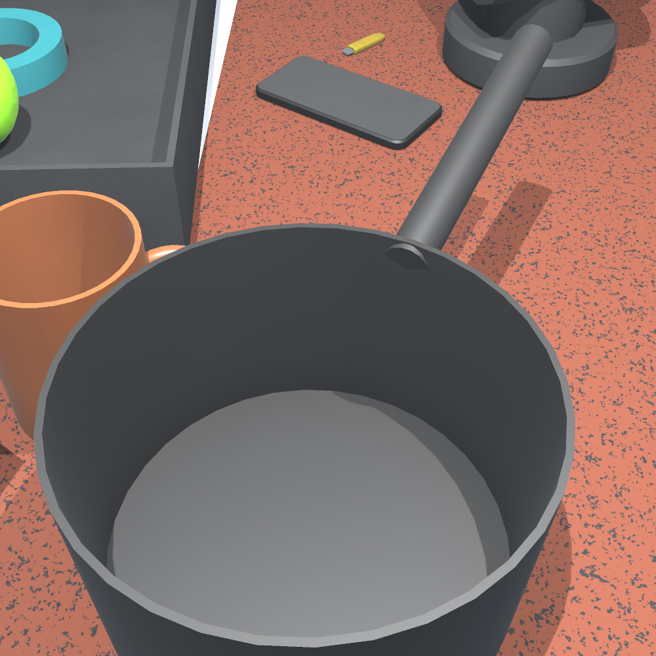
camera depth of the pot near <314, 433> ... 448 mm
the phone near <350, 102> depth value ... 669 mm
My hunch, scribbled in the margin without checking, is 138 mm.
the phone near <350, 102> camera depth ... 669 mm
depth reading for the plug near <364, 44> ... 740 mm
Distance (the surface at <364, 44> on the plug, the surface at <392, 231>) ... 248 mm
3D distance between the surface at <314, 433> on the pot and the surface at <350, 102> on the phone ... 320 mm
